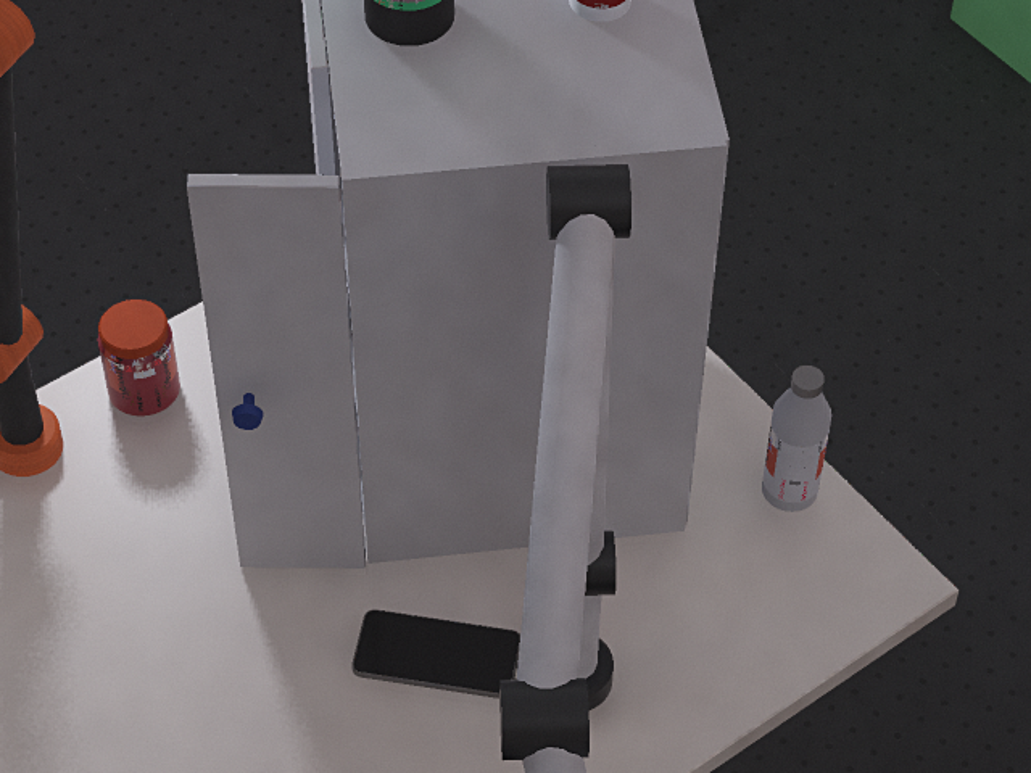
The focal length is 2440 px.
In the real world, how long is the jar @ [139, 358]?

0.12 m

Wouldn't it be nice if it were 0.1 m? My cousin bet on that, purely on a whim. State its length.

0.12 m

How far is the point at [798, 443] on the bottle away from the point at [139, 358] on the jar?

0.65 m

